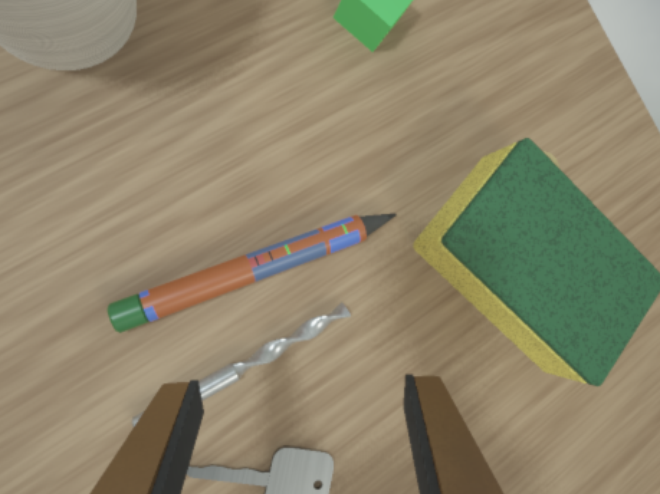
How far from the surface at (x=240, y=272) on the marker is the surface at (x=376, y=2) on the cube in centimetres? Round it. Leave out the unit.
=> 13
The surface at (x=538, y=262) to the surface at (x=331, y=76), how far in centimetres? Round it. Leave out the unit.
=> 12
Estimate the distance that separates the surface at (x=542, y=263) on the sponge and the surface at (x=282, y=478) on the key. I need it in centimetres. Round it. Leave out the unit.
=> 14
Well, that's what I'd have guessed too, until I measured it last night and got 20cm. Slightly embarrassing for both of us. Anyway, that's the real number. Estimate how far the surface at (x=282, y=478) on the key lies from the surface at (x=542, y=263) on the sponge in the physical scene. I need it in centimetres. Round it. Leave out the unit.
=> 20
